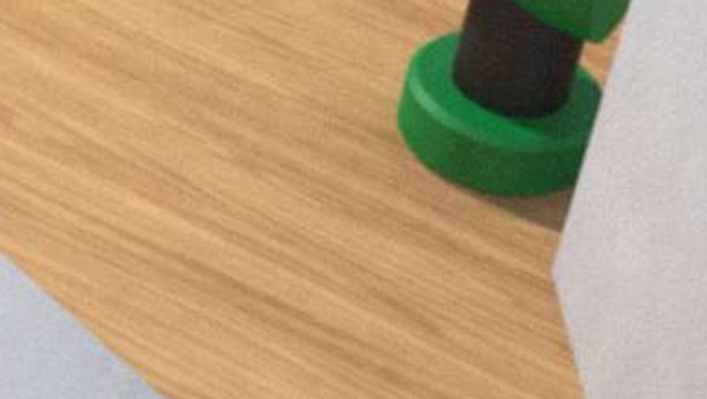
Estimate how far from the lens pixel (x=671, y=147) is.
about 1140 mm
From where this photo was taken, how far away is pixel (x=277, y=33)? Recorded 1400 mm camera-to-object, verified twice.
1400 mm
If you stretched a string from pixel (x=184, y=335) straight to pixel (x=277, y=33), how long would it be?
about 253 mm
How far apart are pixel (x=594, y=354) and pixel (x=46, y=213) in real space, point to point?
about 257 mm
